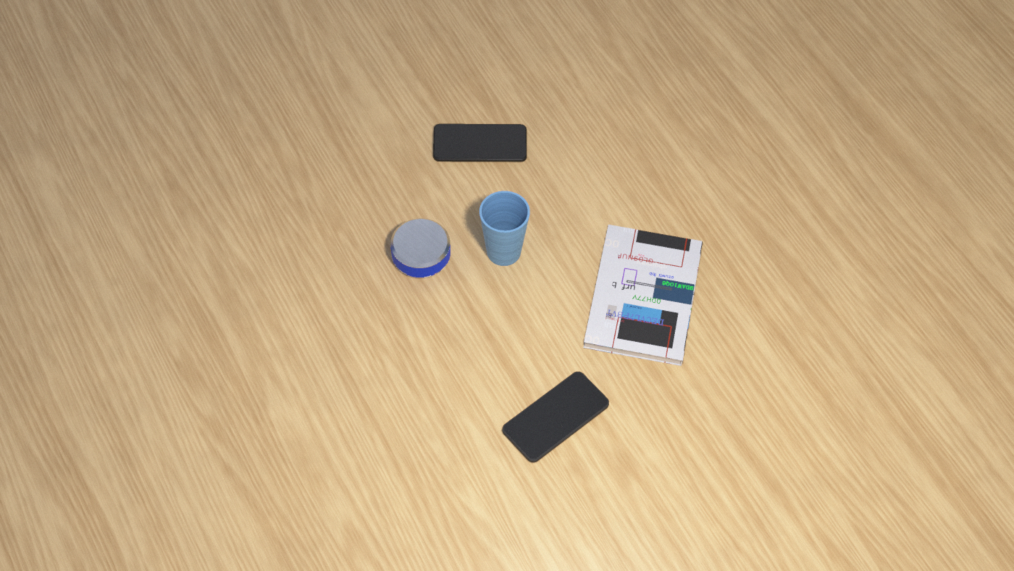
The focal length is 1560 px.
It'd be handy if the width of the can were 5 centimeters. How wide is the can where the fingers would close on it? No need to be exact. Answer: Roughly 8 centimeters.
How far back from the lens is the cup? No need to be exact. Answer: Roughly 225 centimeters.
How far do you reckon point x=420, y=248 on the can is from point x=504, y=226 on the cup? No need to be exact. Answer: Roughly 13 centimeters.
